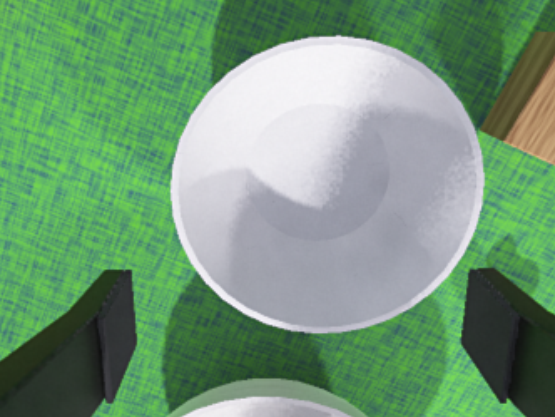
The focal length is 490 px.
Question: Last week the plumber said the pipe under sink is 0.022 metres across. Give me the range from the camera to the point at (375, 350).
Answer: Roughly 0.276 metres.

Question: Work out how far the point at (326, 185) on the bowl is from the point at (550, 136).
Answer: Roughly 0.097 metres.

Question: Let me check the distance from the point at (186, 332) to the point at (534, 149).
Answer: Roughly 0.192 metres.

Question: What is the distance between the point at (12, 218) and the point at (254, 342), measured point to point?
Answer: Roughly 0.142 metres.

